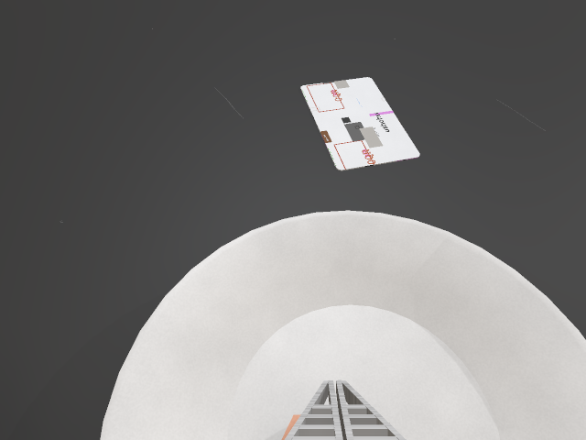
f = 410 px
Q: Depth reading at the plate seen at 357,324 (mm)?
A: 178 millimetres
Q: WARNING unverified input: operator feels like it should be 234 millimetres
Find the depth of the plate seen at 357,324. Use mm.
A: 178 millimetres
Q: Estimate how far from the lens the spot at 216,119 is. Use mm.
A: 266 millimetres
